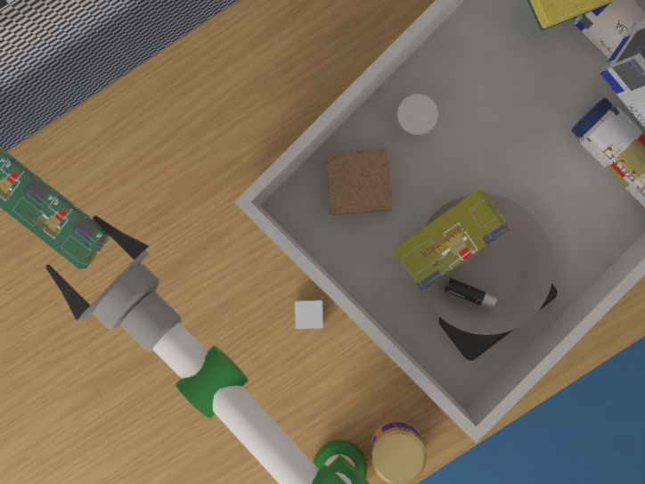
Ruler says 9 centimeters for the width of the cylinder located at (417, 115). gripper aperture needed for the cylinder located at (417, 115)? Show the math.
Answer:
Physical size: about 9.0 cm (your figure)
Answer: 9.0 cm
